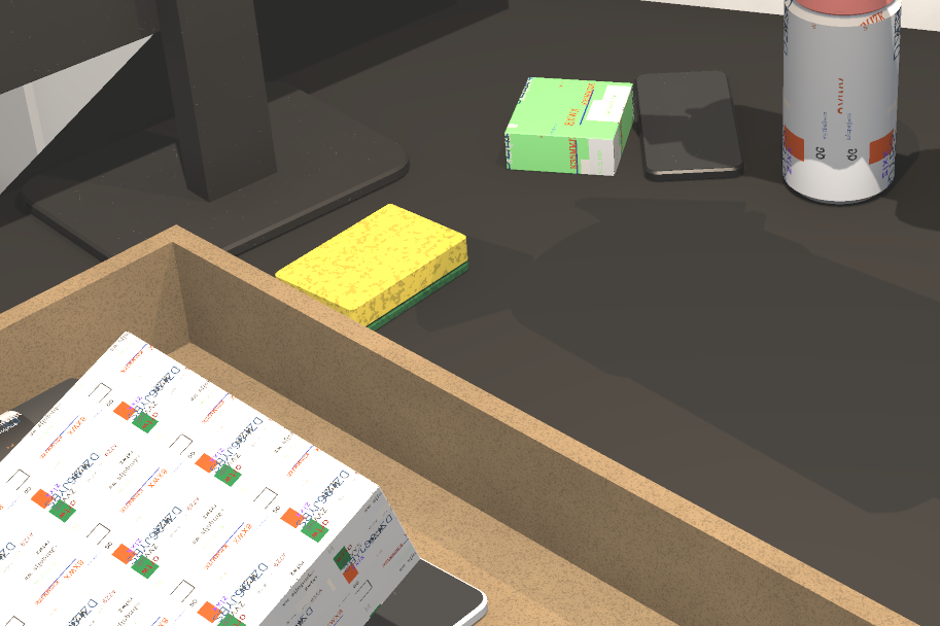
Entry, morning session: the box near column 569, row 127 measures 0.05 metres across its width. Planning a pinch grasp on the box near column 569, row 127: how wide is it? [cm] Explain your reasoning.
Real size = 5.0 cm, as given
No estimate is needed, so the answer is 5.0 cm.
